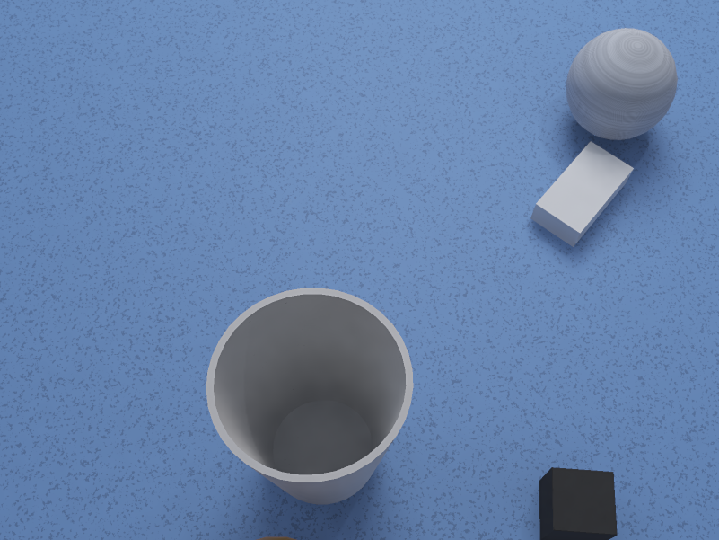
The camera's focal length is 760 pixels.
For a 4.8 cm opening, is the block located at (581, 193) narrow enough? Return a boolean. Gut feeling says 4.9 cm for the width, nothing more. True
